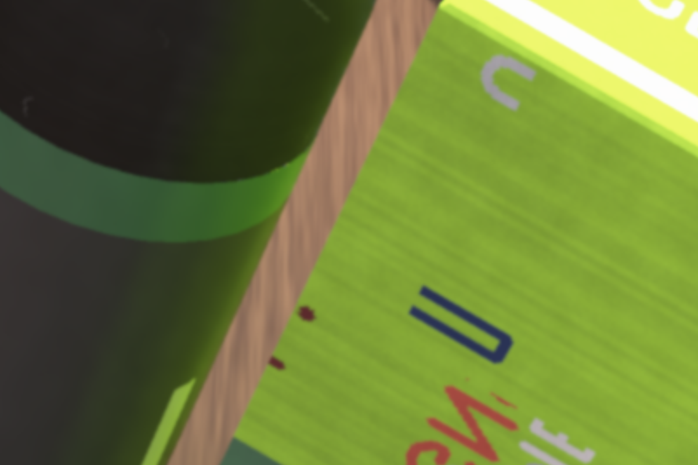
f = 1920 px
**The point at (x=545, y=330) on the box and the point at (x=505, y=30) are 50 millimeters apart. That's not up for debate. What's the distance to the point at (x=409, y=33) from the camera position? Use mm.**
666 millimeters

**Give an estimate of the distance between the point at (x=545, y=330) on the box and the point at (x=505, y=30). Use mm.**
50 millimeters

